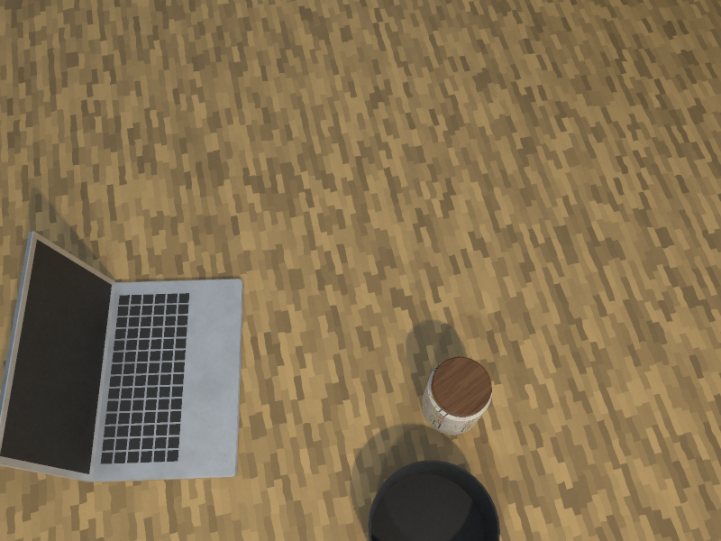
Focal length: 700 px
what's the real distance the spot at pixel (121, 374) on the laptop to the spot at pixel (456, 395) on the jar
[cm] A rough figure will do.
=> Approximately 51 centimetres.
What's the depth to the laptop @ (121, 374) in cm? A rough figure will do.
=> Approximately 107 centimetres.
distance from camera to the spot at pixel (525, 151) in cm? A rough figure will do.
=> Approximately 125 centimetres.
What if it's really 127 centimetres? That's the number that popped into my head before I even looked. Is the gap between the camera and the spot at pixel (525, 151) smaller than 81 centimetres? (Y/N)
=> N.
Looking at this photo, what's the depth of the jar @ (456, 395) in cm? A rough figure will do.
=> Approximately 95 centimetres.
